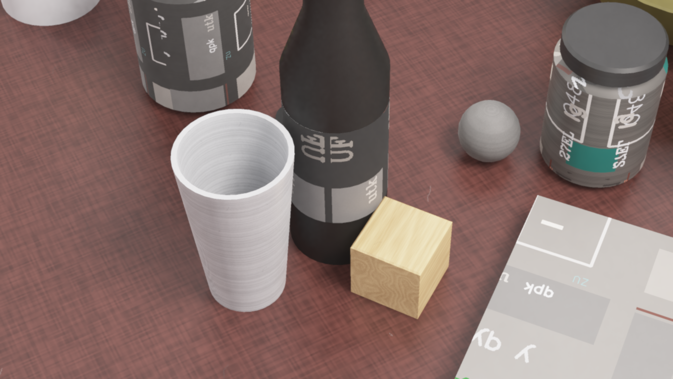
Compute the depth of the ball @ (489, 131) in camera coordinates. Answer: 30.4 in
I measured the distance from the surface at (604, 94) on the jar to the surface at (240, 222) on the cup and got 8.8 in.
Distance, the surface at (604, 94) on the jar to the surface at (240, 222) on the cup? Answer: 8.8 in
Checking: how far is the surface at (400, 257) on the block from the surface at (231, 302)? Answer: 4 in
